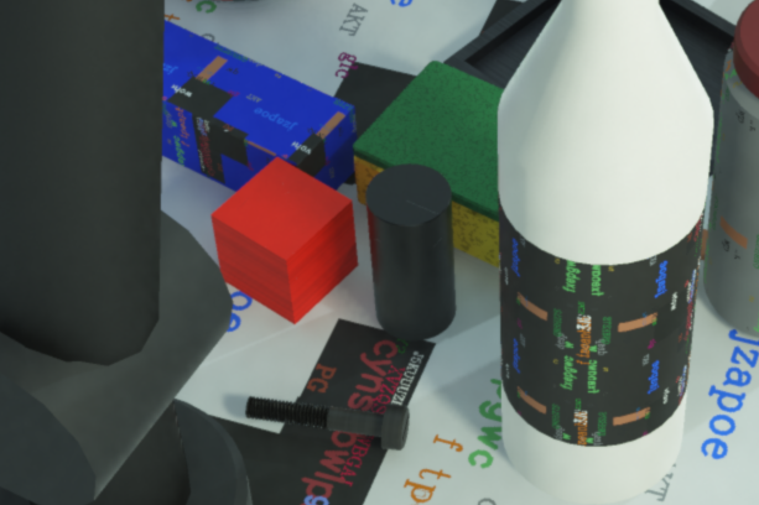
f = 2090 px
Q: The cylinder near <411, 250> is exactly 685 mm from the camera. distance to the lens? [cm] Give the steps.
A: Distance ≈ 68.5 cm (from the question)
So the depth is 68.5 cm.
